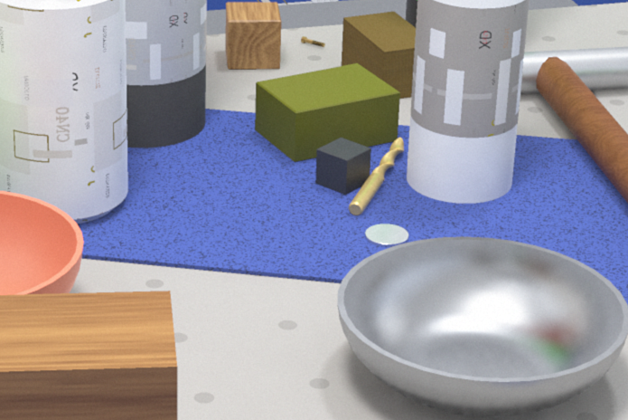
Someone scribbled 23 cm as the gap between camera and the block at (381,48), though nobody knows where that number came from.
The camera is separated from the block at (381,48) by 115 cm.
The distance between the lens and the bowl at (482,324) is 91 cm.
